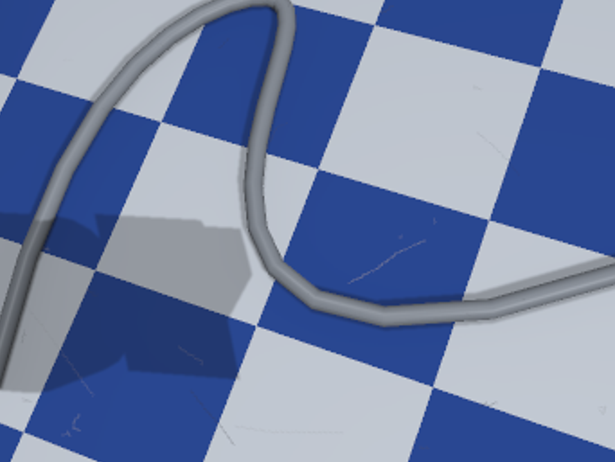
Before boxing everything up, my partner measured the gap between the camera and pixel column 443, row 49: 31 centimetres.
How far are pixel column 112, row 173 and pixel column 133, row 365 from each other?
7 centimetres
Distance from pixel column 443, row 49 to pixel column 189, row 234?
10 centimetres
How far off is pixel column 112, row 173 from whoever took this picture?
30 centimetres
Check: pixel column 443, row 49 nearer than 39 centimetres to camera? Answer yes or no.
yes
